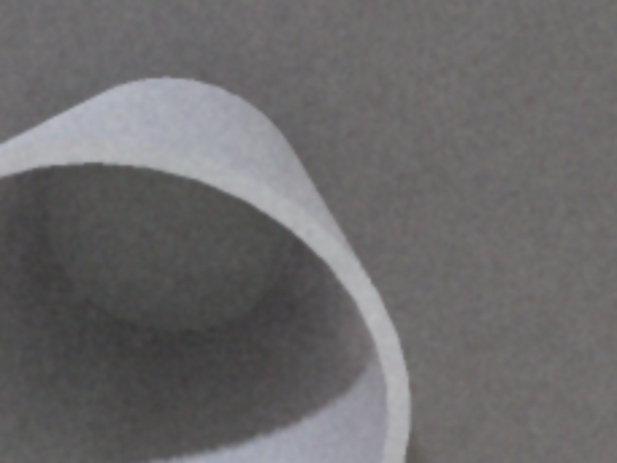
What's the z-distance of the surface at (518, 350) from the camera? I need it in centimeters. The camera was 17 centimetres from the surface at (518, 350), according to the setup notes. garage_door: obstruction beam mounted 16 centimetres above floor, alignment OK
17
